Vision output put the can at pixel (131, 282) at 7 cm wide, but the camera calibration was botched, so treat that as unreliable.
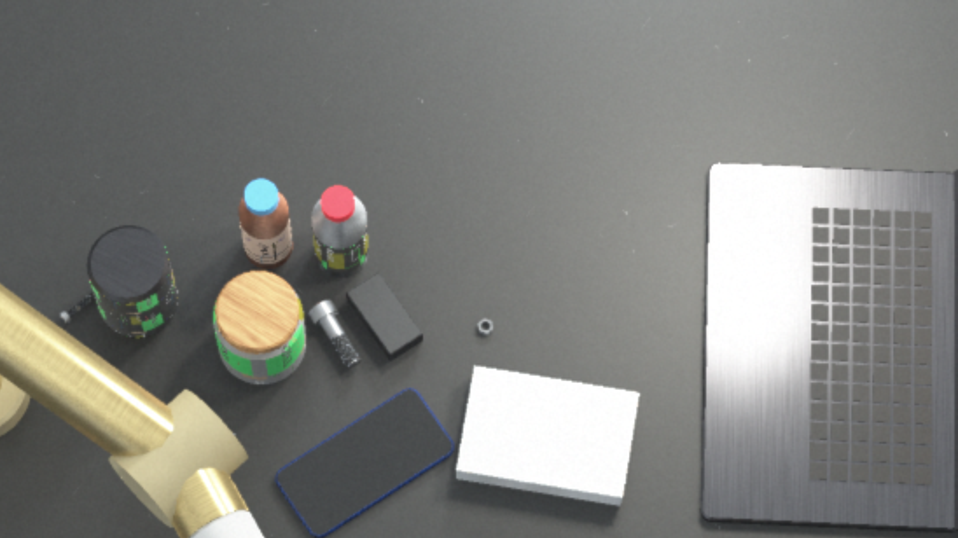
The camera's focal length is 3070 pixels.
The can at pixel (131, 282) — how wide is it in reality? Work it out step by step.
Depth ≈ 274.6 cm
Opposite edges: (94, 291), (172, 271)
Span in the image = √((172 − 94)² + (291 − 271)²) = 81 px
True span = depth × span in the image ÷ focal length = 274.6 × 81 ÷ 3070 = 7.2 cm
